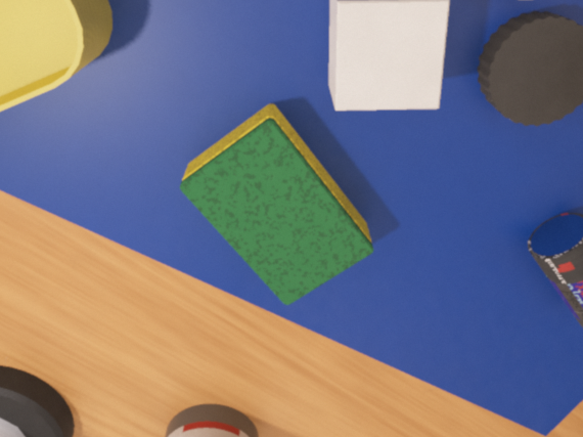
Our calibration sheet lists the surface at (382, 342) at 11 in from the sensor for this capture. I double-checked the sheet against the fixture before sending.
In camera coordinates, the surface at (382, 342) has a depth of 11 in.
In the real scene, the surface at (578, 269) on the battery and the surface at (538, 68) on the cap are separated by 3.1 in, point to point.
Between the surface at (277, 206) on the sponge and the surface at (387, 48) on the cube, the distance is 2.7 in.
